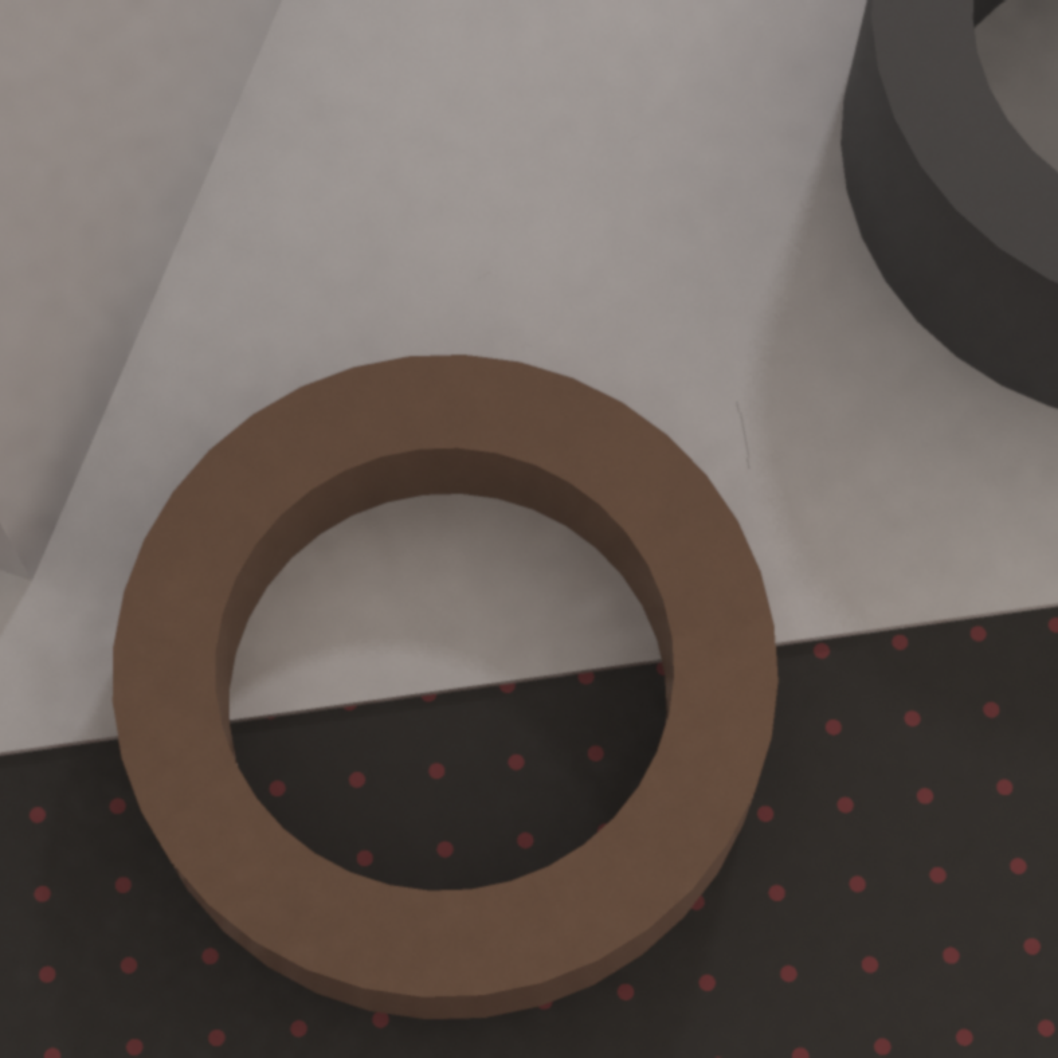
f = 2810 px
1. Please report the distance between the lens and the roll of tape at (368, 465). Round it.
48 cm, roughly.
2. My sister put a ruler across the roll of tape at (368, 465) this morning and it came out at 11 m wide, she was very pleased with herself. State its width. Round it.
11 m can't be right. It looks like about 11 cm.
